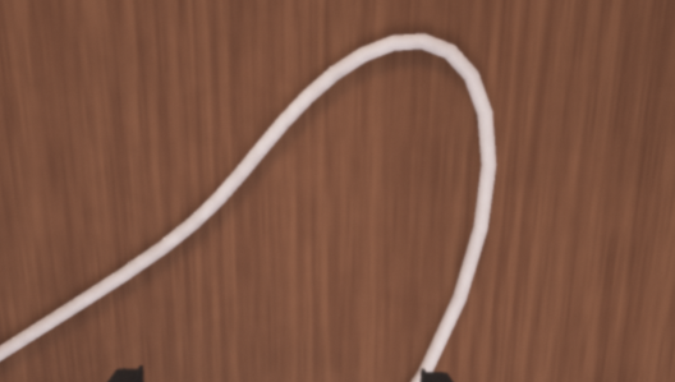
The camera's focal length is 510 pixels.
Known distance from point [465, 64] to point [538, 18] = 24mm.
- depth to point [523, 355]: 167mm
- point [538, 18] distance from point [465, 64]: 24mm
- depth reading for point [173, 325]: 154mm
